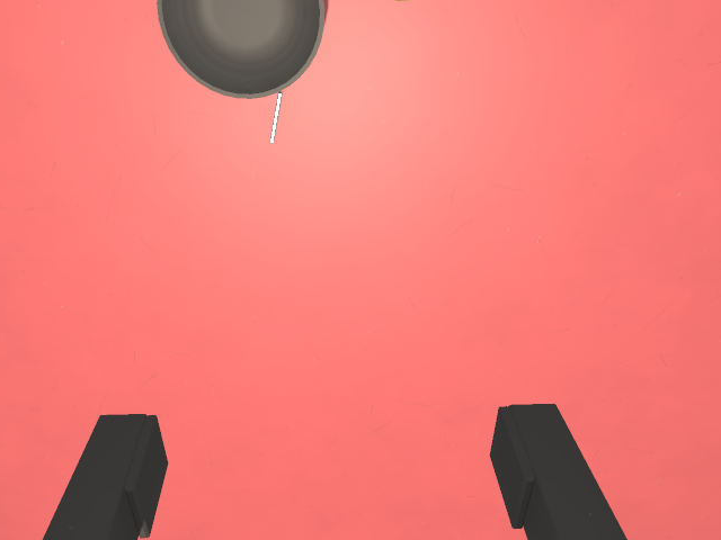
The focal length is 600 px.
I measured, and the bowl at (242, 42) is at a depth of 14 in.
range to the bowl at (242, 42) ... 14 in
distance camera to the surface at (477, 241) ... 17 in
